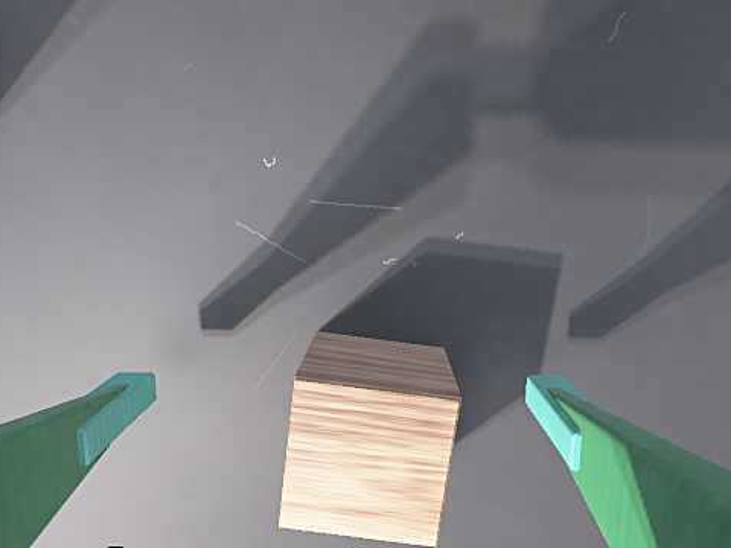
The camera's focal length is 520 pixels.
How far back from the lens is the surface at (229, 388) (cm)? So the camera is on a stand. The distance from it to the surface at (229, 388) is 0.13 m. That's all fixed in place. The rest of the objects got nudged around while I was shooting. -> 13 cm
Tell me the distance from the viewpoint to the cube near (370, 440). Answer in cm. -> 9.7 cm
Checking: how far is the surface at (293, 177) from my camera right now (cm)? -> 12.1 cm
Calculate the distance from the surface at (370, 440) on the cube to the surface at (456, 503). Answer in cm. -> 5 cm
